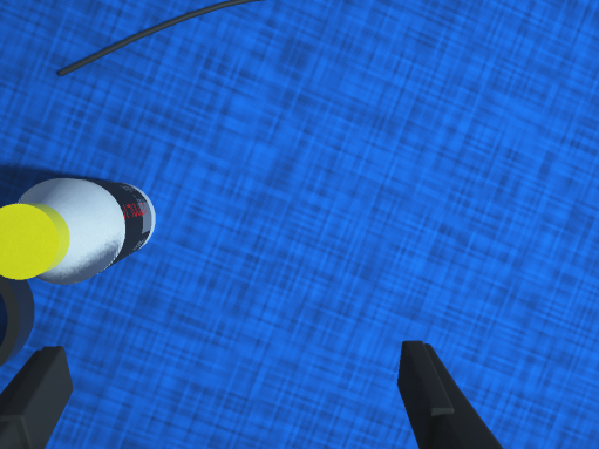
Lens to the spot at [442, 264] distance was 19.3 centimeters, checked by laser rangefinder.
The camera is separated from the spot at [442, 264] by 19.3 centimeters.
